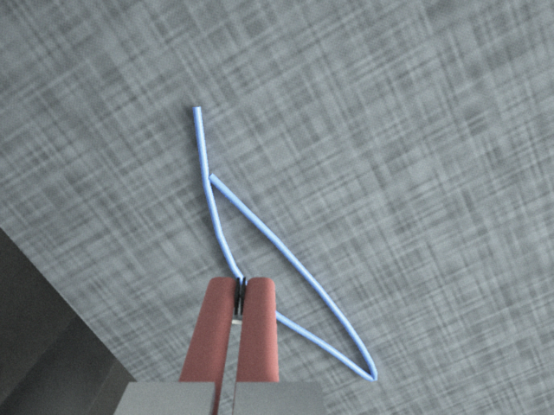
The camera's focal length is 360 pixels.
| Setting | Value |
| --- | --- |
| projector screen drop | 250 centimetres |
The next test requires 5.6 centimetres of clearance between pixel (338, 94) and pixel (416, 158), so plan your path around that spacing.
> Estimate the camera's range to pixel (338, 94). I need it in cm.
~27.1 cm
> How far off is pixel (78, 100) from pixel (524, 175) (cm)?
~35.8 cm
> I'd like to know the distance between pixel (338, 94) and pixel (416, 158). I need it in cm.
~8.3 cm
